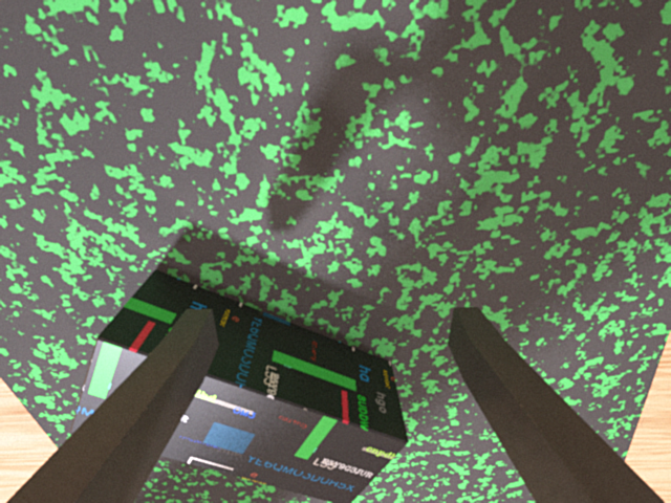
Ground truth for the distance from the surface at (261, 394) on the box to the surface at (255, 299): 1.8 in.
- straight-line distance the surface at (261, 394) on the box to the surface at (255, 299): 1.8 in
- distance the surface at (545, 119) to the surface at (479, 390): 3.8 in
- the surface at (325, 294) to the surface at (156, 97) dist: 3.9 in
